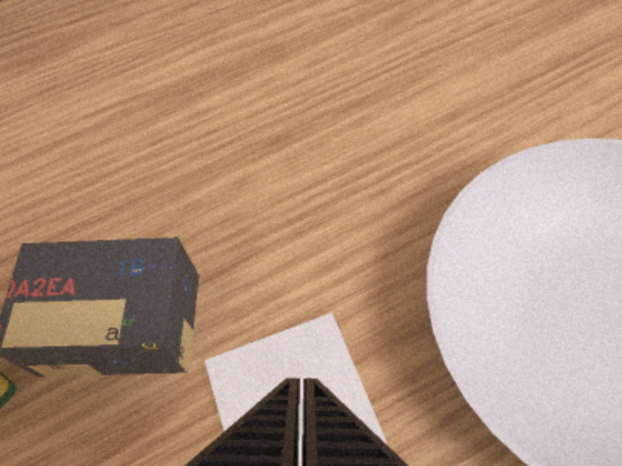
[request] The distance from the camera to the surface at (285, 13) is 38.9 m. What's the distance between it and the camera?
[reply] About 38.9 centimeters, going by the photo. Is 38.9 m a typo?
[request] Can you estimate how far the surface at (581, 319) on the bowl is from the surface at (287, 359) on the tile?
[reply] Around 14 centimeters.
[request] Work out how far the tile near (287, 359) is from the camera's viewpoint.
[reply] About 25.9 centimeters from the camera.
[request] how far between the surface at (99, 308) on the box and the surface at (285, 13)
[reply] The distance is about 25.5 centimeters.
